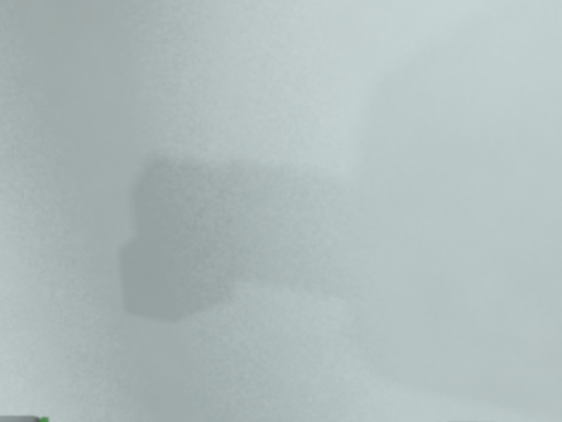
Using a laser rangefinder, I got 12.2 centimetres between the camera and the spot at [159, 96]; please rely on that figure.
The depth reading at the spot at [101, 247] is 13.9 centimetres.
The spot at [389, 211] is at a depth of 12.4 centimetres.
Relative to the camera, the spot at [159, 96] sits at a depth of 12.2 centimetres.
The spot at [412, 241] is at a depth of 12.6 centimetres.
